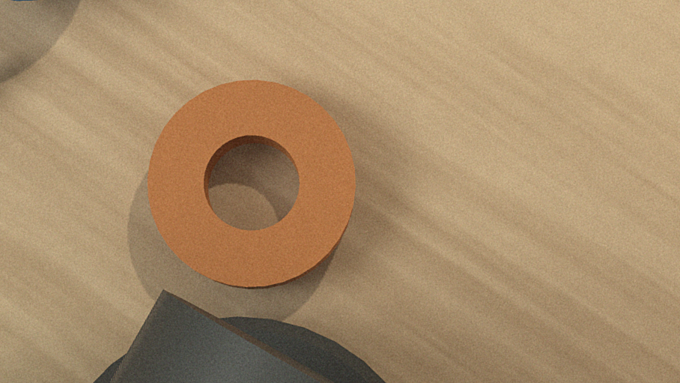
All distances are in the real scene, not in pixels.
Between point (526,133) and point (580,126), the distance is 1.9 cm.
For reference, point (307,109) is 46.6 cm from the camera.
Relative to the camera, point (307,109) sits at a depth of 46.6 cm.
